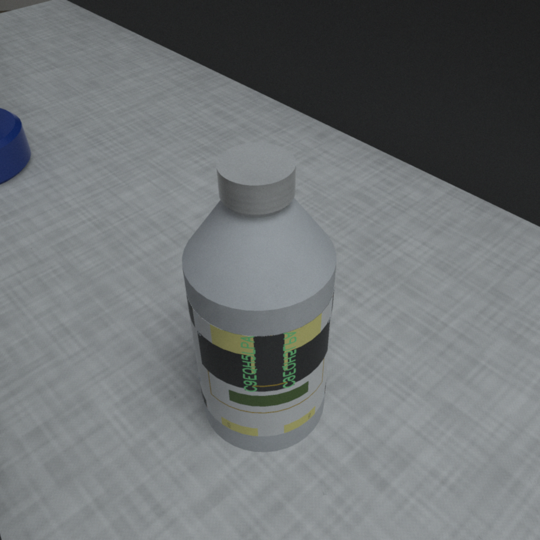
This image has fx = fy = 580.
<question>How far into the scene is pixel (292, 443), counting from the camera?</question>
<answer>29.4 centimetres</answer>
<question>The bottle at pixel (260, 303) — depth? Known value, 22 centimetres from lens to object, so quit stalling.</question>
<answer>22 centimetres</answer>
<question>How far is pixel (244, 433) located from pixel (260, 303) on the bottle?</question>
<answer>9.1 centimetres</answer>
